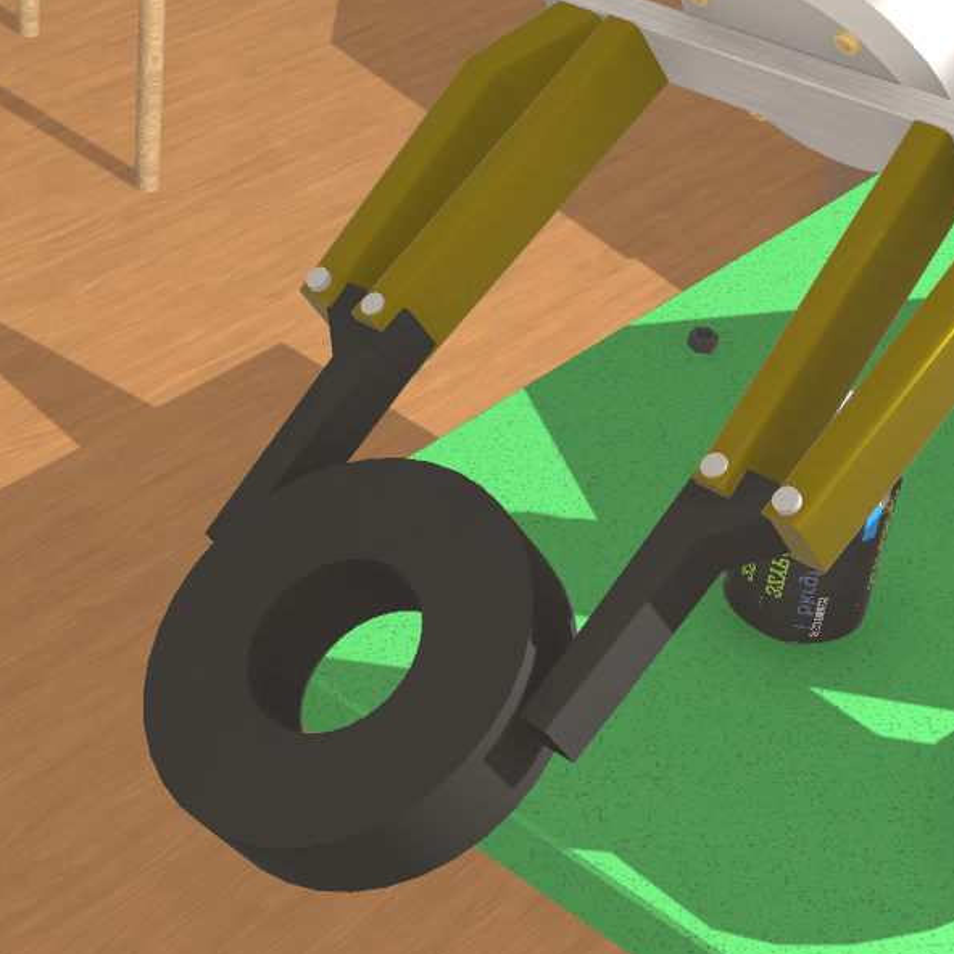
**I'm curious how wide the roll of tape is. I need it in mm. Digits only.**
69

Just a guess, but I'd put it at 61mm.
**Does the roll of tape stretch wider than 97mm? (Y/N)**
N

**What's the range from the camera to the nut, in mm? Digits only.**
1137

